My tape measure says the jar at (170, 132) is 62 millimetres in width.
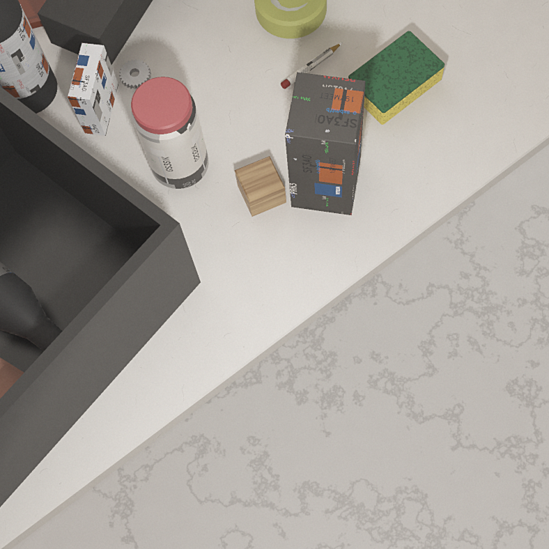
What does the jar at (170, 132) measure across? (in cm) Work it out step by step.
True size ≈ 6.2 cm (from the question)
No estimate is needed, so the answer is 6.2 cm.
